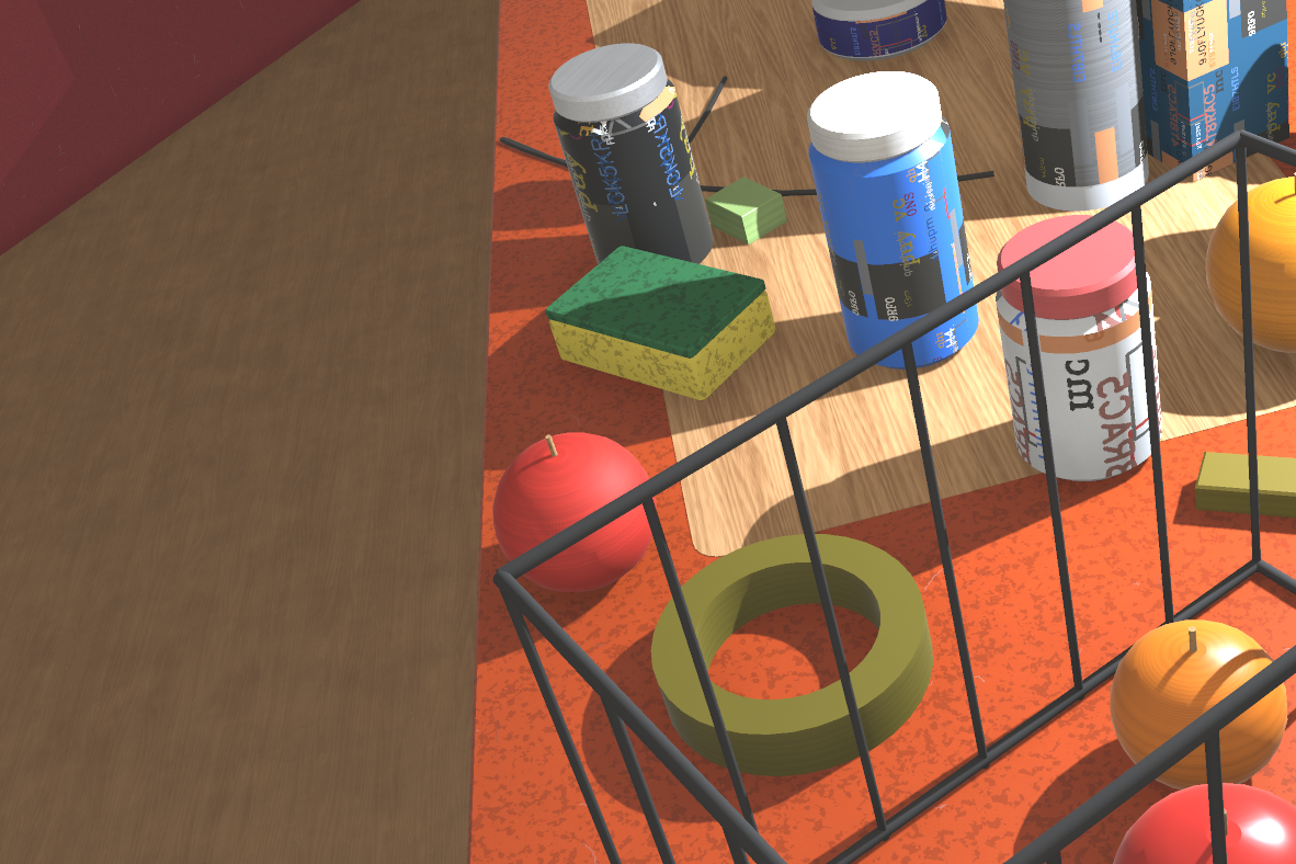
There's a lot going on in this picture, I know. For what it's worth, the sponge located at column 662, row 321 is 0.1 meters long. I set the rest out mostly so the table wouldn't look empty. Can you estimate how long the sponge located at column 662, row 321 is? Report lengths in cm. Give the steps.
Real span = 10.0 cm (from the question)
There's nothing to calculate: the length is 10.0 cm.
